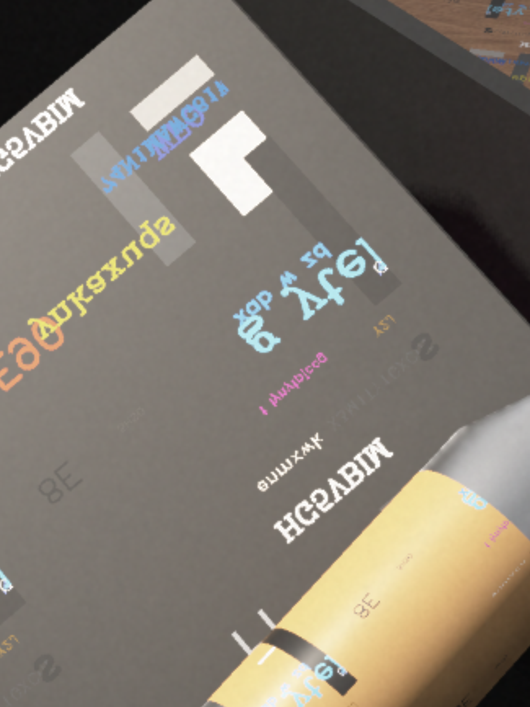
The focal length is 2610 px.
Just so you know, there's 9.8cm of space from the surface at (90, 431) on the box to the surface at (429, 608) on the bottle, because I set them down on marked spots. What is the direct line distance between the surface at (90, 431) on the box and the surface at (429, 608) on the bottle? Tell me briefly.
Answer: It comes to 9.8cm.
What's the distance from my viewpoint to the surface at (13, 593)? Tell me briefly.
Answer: That's 55.2cm.
